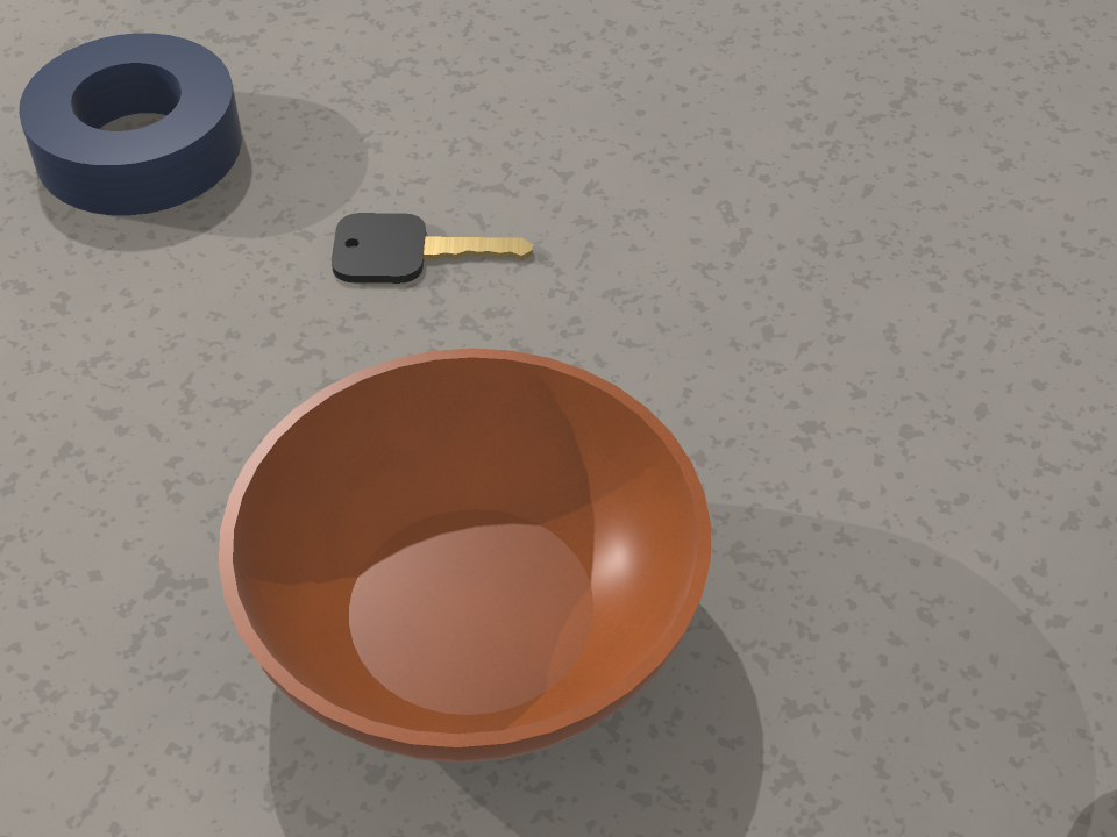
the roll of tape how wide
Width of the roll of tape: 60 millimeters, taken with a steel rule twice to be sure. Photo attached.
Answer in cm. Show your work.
Actual size: about 6.0 cm (as stated)
No estimate is needed, so the answer is 6.0 cm.
